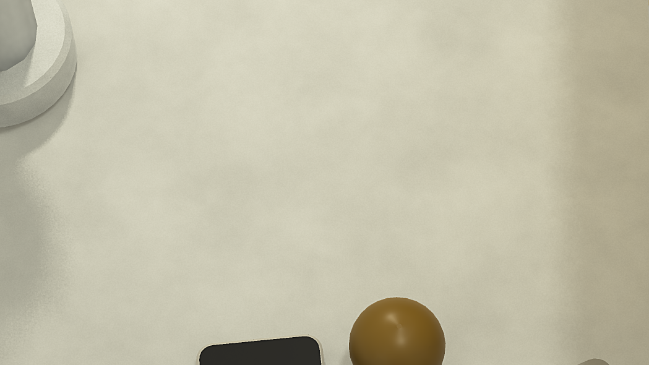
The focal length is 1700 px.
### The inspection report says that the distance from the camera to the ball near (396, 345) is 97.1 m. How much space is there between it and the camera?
About 97.1 centimeters, going by the photo. Is 97.1 m a typo?

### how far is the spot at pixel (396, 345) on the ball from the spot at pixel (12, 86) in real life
~30.2 centimeters

